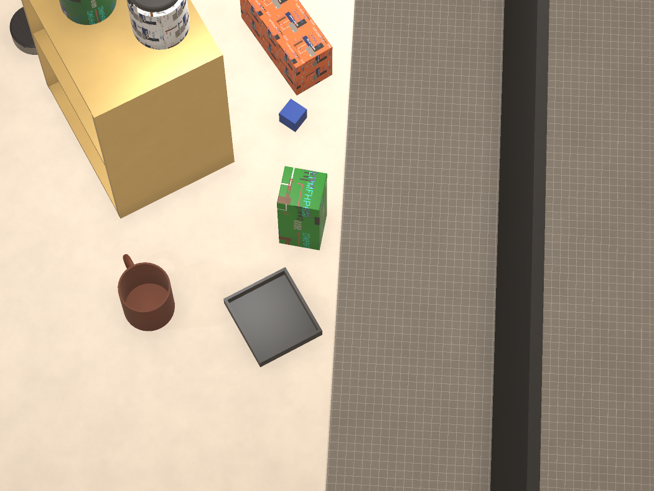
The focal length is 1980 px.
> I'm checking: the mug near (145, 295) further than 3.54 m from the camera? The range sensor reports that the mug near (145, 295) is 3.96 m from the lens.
yes
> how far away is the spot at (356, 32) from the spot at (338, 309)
It comes to 0.75 m.
